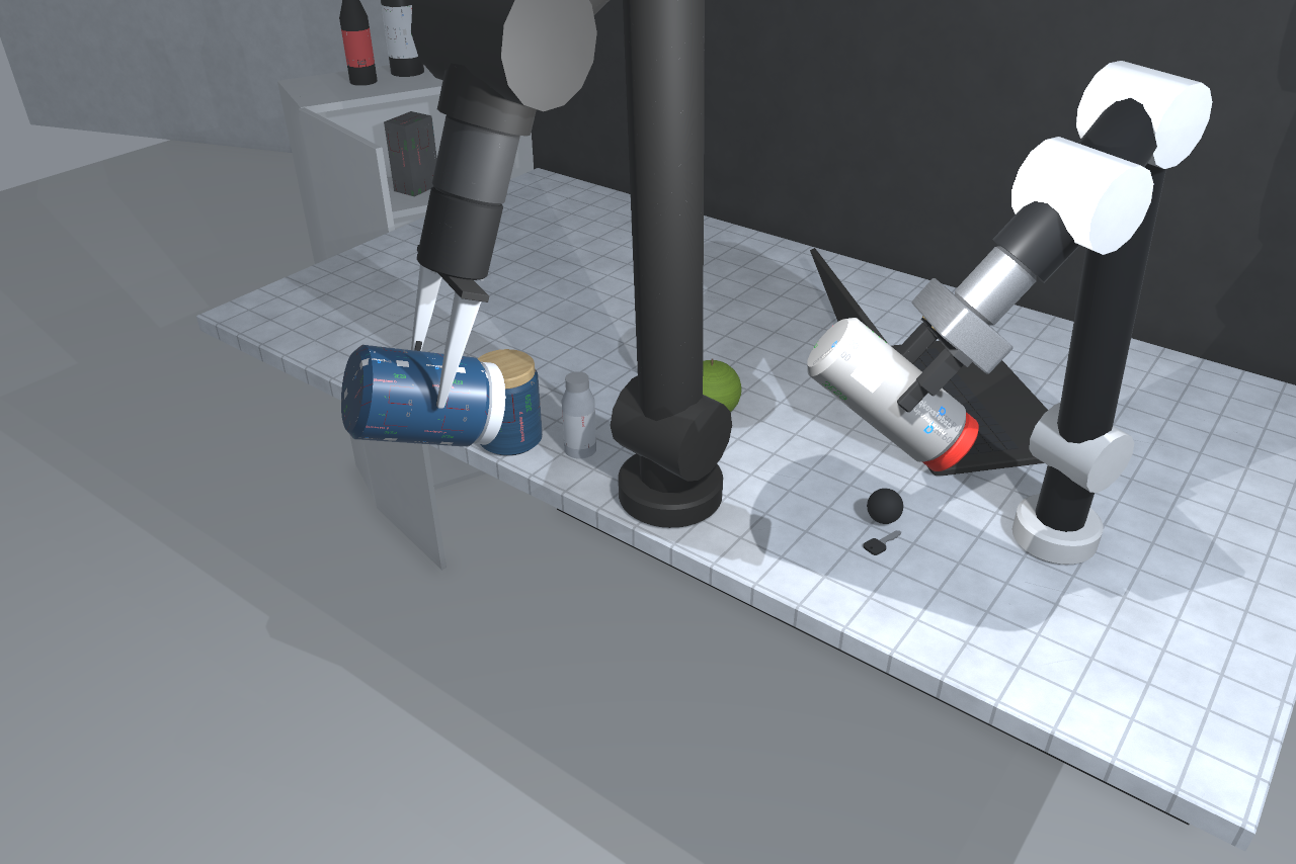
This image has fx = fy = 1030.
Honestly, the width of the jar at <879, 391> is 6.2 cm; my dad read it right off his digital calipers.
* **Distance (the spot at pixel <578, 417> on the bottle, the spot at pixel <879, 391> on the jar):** 52.6 cm
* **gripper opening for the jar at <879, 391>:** 6.2 cm
